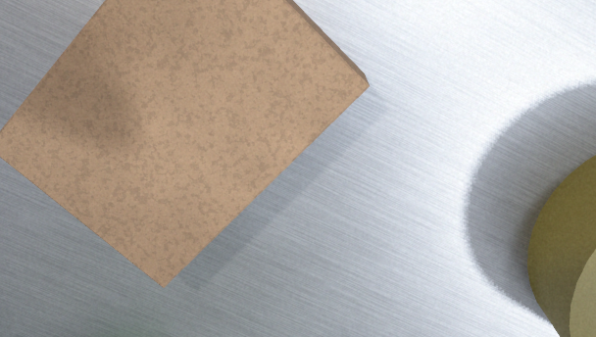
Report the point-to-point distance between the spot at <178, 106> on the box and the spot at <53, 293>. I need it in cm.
approx. 12.8 centimeters
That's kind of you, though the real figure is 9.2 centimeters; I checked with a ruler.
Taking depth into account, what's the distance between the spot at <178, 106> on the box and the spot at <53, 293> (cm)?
9.2 centimeters
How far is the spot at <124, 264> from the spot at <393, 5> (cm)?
approx. 12 centimeters
